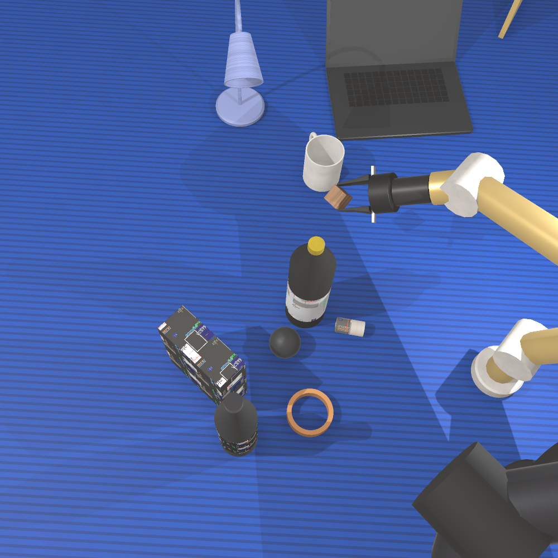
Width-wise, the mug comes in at 0.086 meters.
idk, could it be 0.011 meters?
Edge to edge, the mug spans 0.086 meters.
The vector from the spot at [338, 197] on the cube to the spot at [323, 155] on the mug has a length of 0.317 meters.
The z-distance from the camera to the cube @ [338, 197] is 1.252 meters.
